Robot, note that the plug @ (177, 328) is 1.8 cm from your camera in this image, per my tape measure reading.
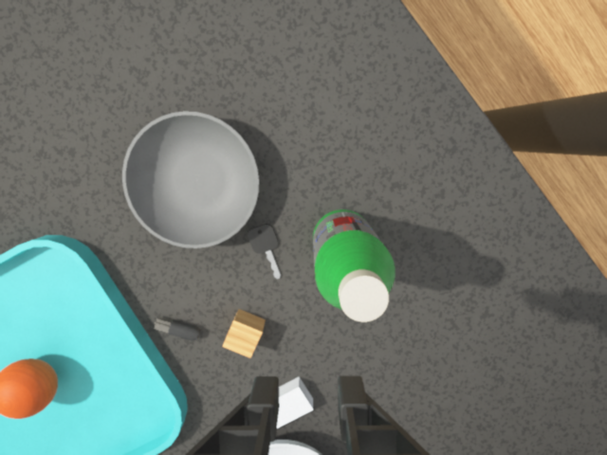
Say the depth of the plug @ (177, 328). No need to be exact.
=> Roughly 44 cm. The 1.8 cm figure must have the wrong number or unit.
